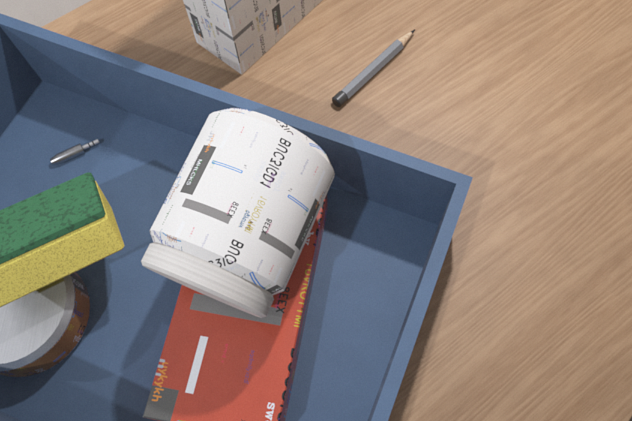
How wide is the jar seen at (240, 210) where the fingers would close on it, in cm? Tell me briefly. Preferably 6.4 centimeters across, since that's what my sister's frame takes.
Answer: 8.3 centimetres wide.
